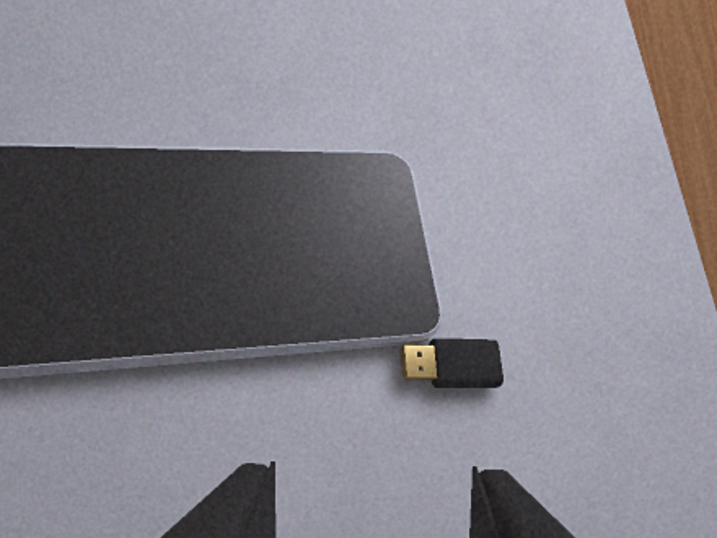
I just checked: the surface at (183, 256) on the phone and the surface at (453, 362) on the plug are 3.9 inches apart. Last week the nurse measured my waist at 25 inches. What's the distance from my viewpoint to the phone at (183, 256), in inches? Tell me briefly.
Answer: 9 inches from the camera.
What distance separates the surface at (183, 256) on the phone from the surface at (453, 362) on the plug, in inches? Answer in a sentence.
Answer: It's 3.9 inches.
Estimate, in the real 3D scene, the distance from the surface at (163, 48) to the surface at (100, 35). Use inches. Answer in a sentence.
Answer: I get 0.9 inches.
